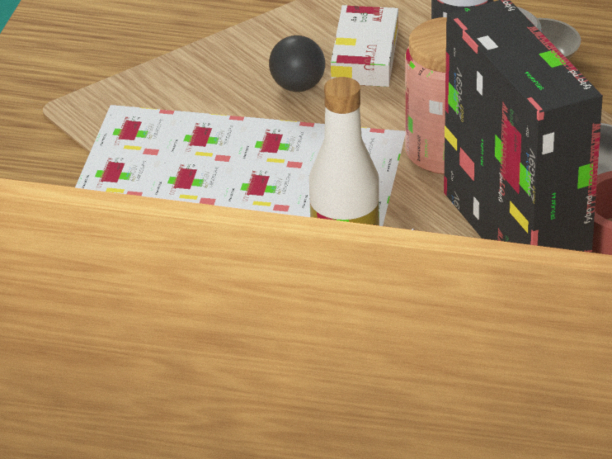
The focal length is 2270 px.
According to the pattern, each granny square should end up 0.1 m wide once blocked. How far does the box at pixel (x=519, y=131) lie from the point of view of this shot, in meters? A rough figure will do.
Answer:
2 m.
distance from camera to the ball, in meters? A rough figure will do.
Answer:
2.3 m.
